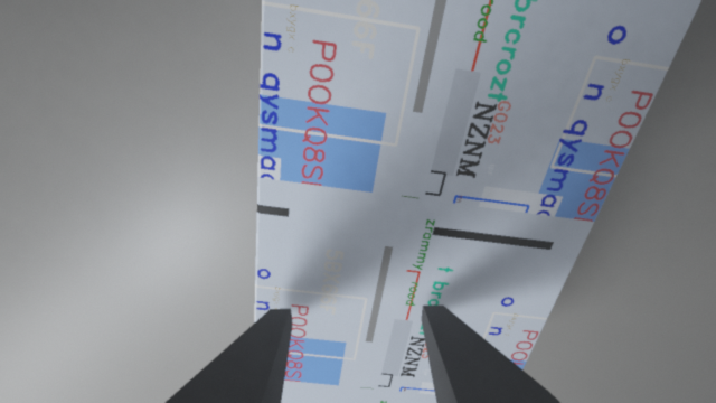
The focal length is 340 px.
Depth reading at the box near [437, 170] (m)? Roughly 0.097 m from the viewpoint.
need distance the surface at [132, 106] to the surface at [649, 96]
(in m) Roughly 0.194 m in a straight line.
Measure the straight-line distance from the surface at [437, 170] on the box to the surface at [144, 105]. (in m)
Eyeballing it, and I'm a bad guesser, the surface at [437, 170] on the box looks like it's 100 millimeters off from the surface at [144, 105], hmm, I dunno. Estimated: 0.141 m.
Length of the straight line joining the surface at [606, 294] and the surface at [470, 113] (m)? Just about 0.183 m.
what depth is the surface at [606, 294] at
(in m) I'd estimate 0.204 m.
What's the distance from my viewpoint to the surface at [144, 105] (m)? 0.158 m.
